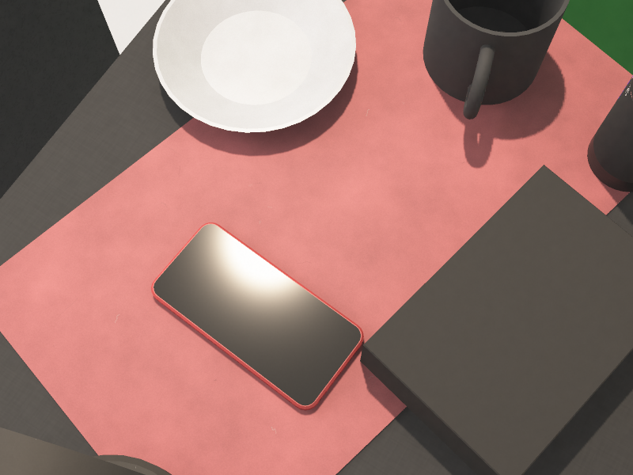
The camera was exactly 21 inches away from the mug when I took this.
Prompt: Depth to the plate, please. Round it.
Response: 24 inches

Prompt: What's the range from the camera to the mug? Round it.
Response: 21 inches

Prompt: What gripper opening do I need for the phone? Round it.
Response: 3 inches

